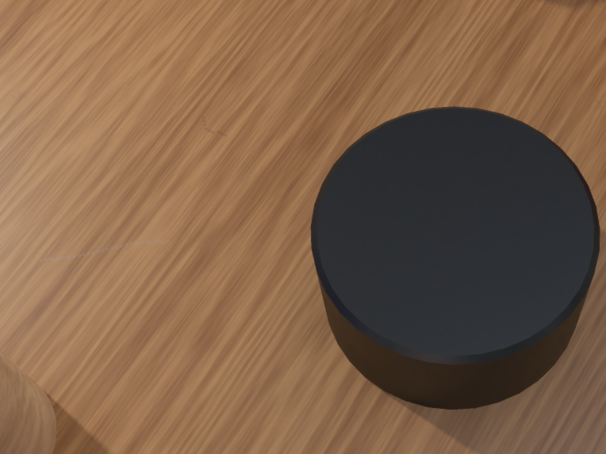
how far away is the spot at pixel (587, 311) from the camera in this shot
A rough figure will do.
20 cm
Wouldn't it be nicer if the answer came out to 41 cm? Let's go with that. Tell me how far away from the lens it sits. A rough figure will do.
20 cm
